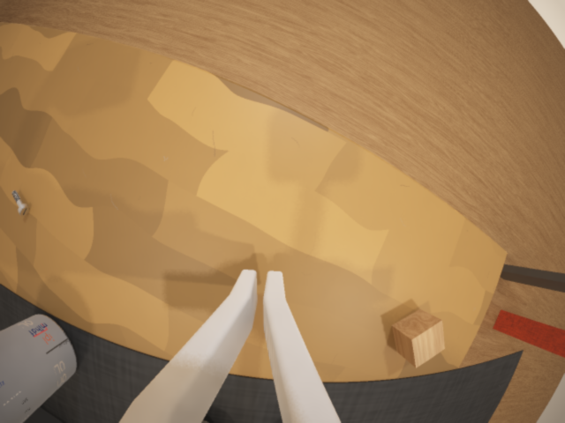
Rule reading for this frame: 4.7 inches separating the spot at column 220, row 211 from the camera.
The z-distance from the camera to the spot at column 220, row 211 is 4.7 inches.
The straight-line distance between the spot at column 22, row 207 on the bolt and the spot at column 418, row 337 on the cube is 9.5 inches.
